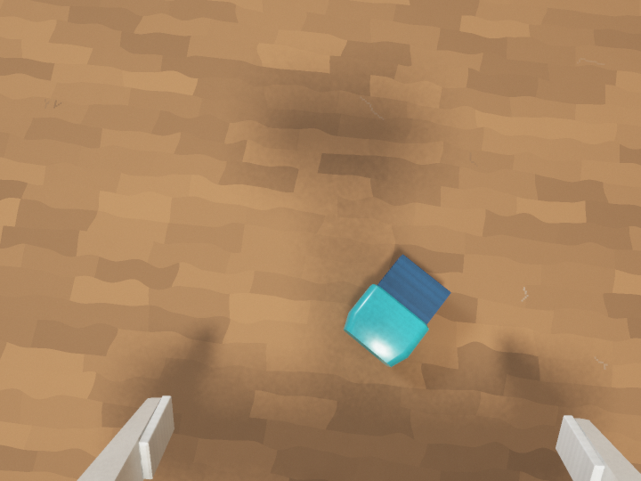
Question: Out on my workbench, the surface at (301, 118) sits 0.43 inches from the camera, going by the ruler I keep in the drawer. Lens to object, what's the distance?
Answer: It looks closer to 7.7 inches, so I'd double-check that 0.43 inches.

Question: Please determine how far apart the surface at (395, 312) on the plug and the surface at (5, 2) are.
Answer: 7.9 inches

